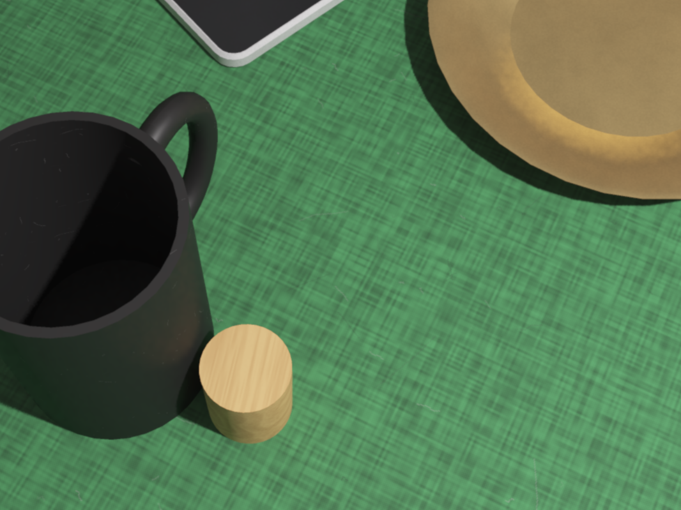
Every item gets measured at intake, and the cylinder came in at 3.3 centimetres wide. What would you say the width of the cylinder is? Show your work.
Physical size ≈ 3.3 cm, as given
Answer: 3.3 cm
